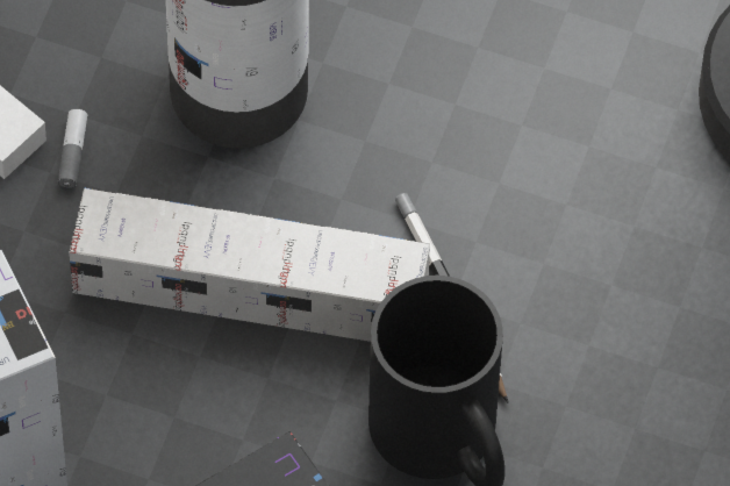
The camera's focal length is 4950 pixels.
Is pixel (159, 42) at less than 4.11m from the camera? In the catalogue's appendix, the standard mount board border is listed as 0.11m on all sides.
Yes.
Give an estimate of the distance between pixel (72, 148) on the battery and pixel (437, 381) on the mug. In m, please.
0.24m.
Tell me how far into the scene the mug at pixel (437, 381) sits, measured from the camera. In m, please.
2.63m.
